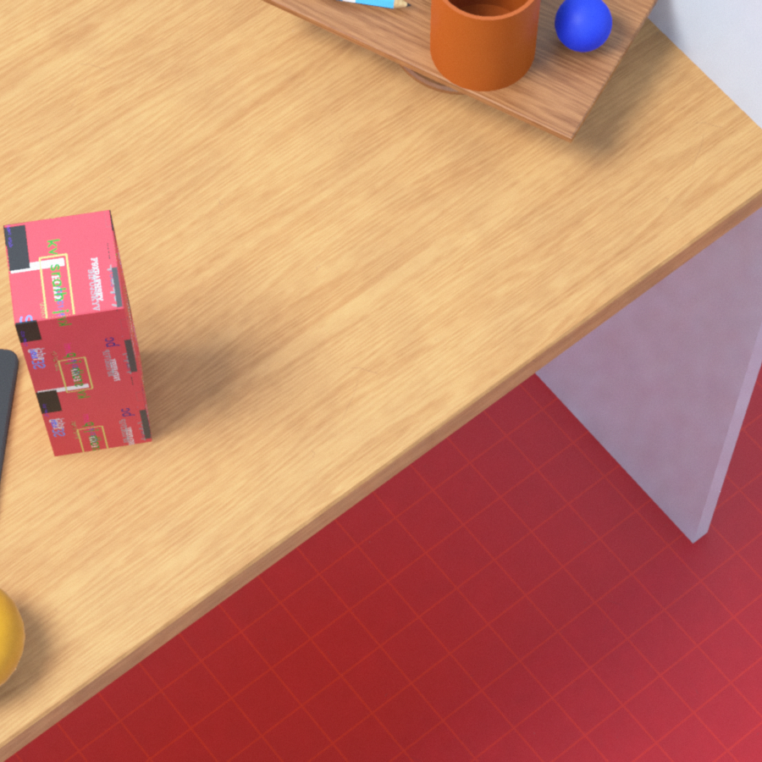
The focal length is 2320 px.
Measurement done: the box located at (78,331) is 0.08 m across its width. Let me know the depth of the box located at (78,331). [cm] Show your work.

Physical span ≈ 8.0 cm (given)
Endpoints: (20, 342), (132, 324)
Span in pixels = sqrt((132 - 20)^2 + (342 - 324)^2) = 113 px
Depth = focal length * physical span / span in pixels = 2320 * 8.0 / 113 = 164.2 cm
